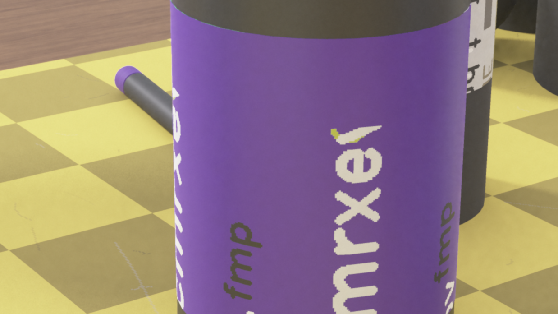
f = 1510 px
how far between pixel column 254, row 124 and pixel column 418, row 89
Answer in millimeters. 35
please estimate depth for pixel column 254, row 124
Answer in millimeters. 315
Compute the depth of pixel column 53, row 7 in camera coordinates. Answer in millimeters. 3118
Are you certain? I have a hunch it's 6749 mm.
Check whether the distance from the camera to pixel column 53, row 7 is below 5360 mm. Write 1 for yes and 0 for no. 1
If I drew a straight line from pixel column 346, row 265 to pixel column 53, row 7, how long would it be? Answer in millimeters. 2854
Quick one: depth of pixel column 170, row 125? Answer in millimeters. 492
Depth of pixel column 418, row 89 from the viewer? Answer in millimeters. 316
